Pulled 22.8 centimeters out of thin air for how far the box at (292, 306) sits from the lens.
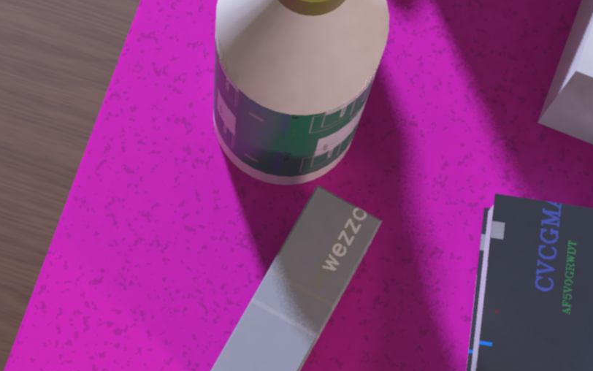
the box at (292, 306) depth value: 60.8 centimeters.
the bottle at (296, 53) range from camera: 54.8 centimeters.
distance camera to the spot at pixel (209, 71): 69.8 centimeters.
